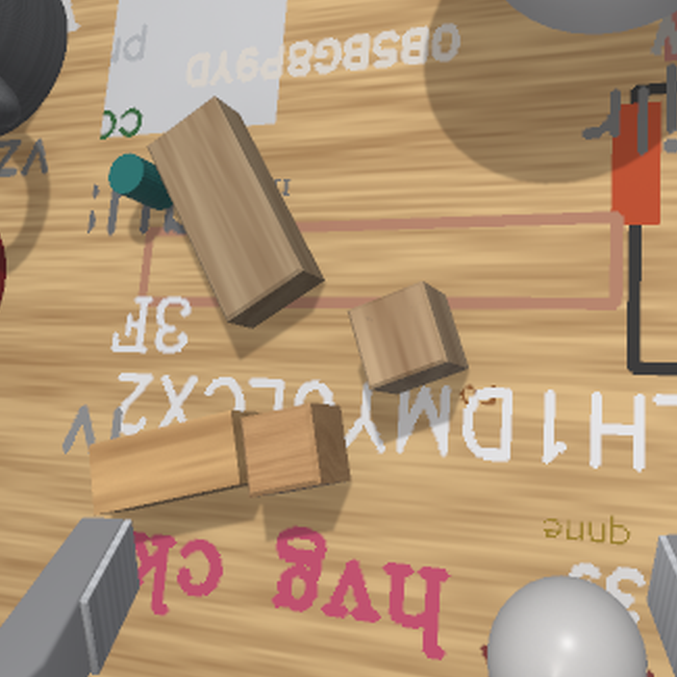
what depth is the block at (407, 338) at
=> 8.5 inches
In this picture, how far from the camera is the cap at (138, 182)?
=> 10.6 inches
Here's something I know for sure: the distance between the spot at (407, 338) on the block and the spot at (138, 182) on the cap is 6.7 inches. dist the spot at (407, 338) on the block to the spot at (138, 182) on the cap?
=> 6.7 inches
